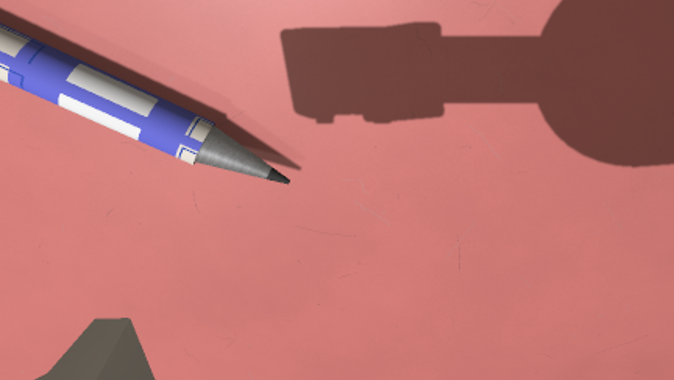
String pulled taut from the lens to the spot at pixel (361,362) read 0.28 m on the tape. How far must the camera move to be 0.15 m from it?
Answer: 0.13 m
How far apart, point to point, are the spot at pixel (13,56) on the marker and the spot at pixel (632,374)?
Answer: 0.255 m
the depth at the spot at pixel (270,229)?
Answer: 0.242 m
